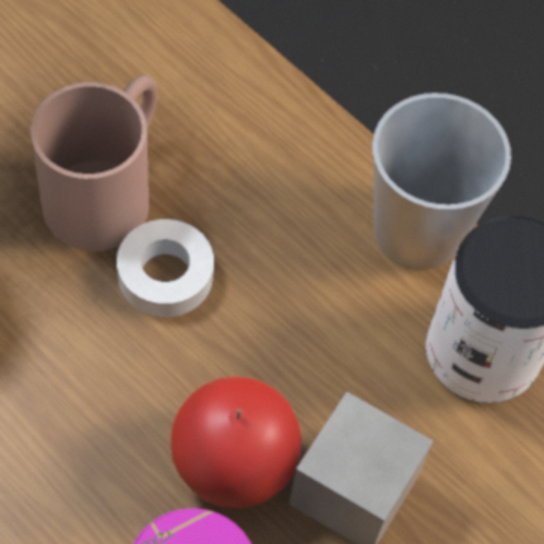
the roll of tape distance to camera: 93.8 centimetres
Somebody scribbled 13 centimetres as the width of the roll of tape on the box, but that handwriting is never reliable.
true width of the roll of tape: 6 centimetres
